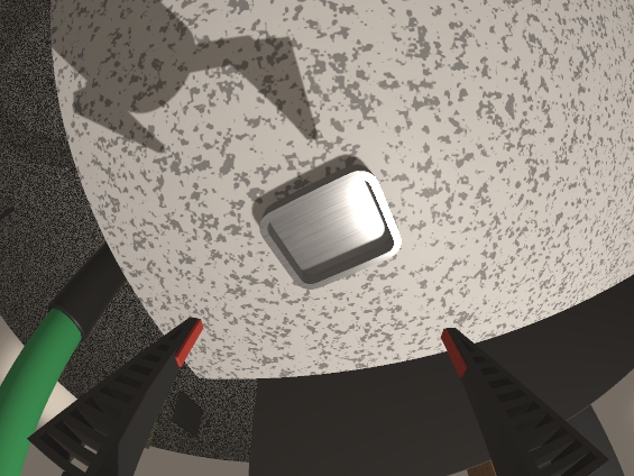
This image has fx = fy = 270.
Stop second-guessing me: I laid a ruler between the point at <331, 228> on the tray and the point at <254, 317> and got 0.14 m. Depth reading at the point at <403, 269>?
0.256 m
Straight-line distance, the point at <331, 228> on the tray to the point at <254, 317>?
0.14 m
